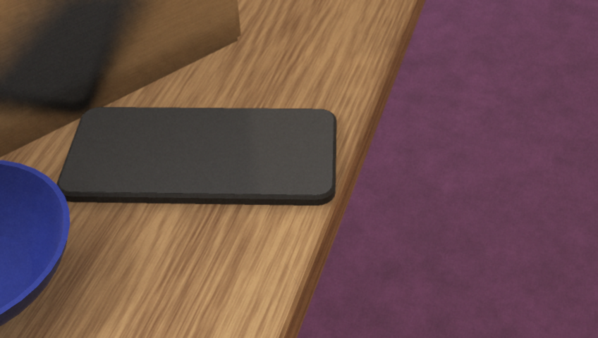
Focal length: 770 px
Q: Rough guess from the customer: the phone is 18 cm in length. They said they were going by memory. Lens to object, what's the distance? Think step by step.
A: Actual size ≈ 15.8 cm
Endpoints: (67, 154), (336, 157)
Size in the image = sqrt((336 - 67)^2 + (157 - 154)^2) = 269 px
Distance from the camera = focal length * actual size / size in the image = 770 * 15.8 / 269 = 45.2 cm
